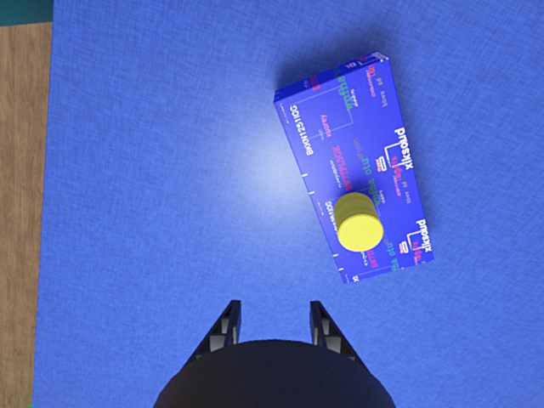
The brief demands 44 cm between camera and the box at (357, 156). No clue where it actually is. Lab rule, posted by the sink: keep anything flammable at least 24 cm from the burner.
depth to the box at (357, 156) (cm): 34
